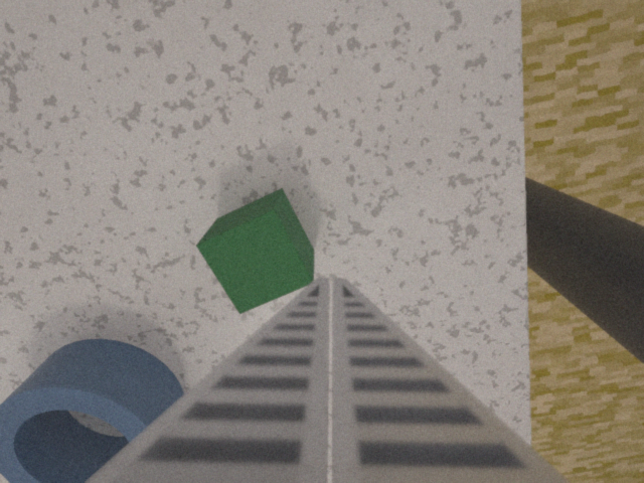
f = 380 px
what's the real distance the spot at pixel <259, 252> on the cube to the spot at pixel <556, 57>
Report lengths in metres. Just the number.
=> 1.154
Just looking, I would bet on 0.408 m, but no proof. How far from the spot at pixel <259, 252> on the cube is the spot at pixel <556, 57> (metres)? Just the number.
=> 1.154
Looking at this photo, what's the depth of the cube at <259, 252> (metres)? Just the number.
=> 0.198
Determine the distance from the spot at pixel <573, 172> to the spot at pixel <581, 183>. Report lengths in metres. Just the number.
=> 0.046
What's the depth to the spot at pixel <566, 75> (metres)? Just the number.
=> 1.03
